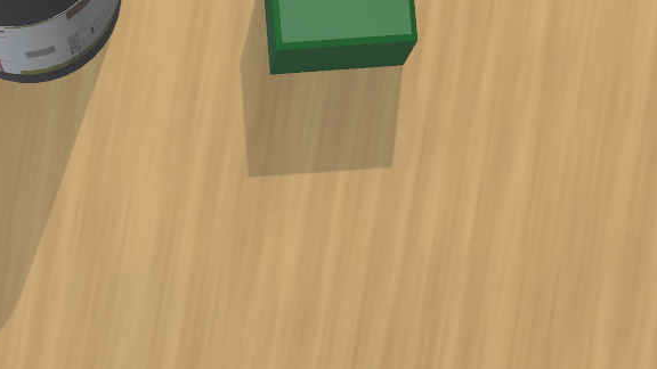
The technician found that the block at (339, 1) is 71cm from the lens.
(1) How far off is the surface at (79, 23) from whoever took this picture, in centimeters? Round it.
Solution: The z-distance from the camera to the surface at (79, 23) is 68cm.
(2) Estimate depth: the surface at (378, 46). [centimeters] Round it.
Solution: The camera is separated from the surface at (378, 46) by 72cm.
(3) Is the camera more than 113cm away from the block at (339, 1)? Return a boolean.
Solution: false
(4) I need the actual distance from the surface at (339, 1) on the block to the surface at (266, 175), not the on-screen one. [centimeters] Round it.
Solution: A straight line from the surface at (339, 1) on the block to the surface at (266, 175) would be 7cm long.
